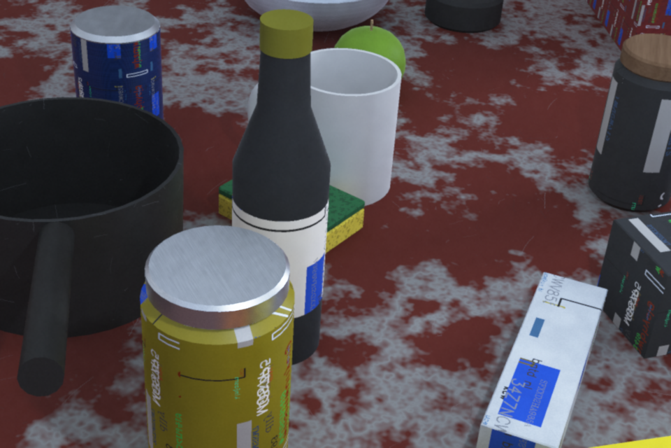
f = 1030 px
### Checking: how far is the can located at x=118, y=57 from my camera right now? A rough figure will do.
The camera is 84 cm from the can located at x=118, y=57.

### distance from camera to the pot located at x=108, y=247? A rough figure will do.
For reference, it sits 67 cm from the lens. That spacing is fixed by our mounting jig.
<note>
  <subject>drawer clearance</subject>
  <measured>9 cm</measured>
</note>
The depth is 67 cm.

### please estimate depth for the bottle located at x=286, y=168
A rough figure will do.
Depth: 61 cm.

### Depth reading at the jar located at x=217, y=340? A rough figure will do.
The camera is 51 cm from the jar located at x=217, y=340.

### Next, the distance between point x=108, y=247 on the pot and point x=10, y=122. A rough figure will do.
Straight line: 17 cm.

